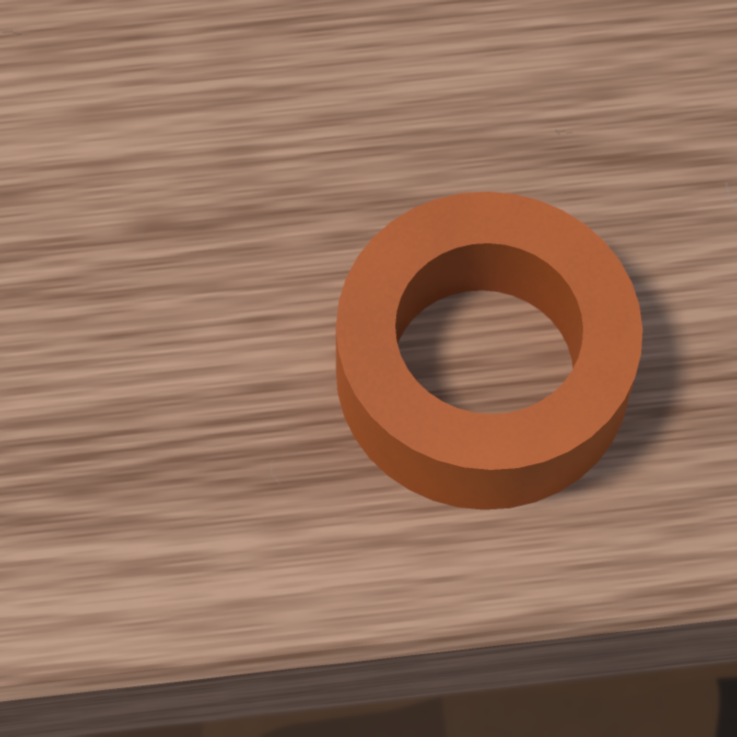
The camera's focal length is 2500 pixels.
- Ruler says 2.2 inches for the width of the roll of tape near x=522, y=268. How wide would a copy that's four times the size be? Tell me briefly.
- It works out to 8.8 inches.
